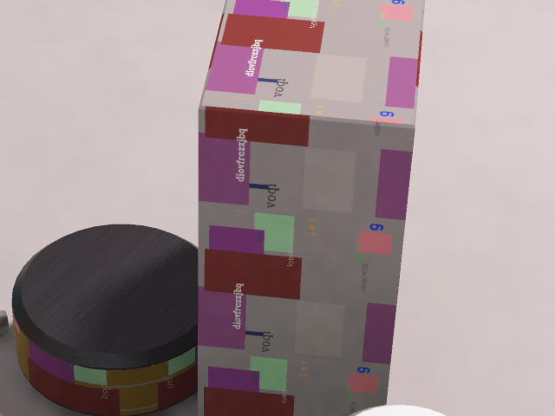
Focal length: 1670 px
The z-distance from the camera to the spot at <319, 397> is 55 centimetres.
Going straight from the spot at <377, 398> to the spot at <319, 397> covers 2 centimetres.
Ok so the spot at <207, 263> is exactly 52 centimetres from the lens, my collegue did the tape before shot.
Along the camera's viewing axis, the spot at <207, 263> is 52 centimetres out.
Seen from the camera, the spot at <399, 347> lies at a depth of 70 centimetres.
